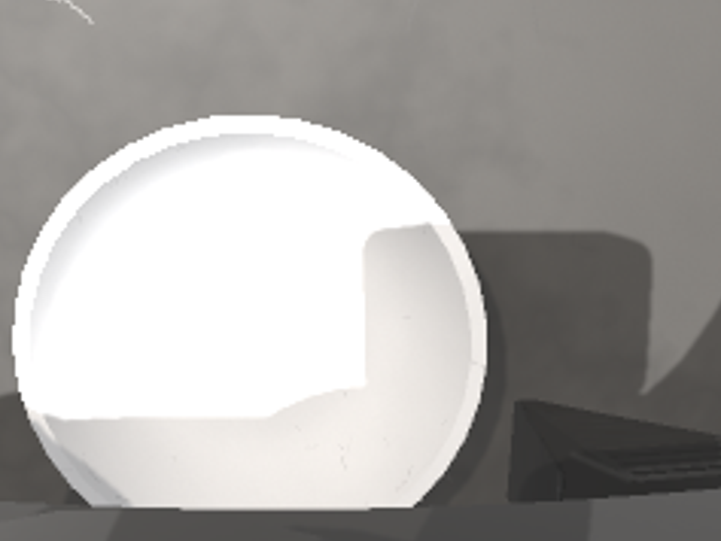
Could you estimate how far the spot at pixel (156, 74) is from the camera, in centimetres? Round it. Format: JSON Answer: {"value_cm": 18}
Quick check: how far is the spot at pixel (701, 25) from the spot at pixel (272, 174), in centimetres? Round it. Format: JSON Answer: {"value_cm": 9}
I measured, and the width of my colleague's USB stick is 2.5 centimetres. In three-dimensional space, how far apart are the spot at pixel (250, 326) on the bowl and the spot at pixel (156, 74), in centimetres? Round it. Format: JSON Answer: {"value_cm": 5}
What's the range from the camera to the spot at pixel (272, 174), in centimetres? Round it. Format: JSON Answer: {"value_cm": 17}
